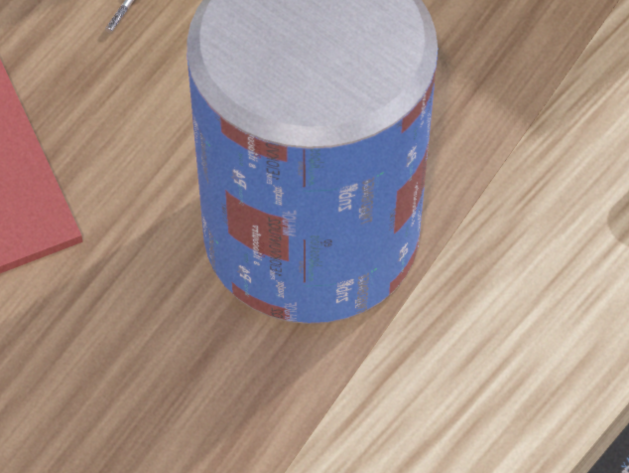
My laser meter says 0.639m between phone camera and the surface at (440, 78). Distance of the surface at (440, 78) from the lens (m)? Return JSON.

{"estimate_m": 0.639}

